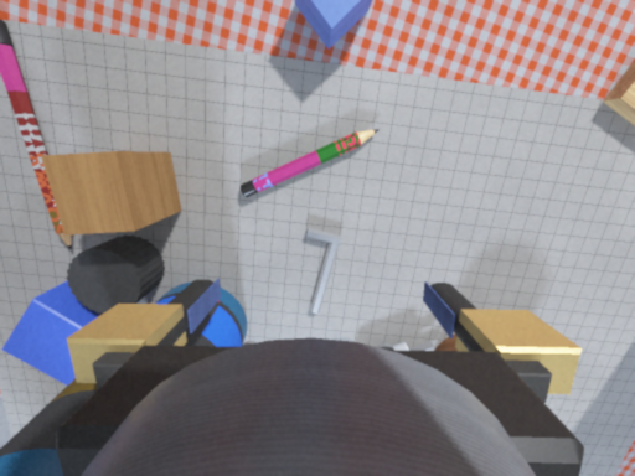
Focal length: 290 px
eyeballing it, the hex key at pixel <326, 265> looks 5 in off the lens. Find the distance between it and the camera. Looks like 7.5 in.
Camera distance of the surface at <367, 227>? Close to 7.5 in.
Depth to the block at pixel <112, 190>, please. Looks like 5.1 in.
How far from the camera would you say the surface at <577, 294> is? Around 8.1 in.
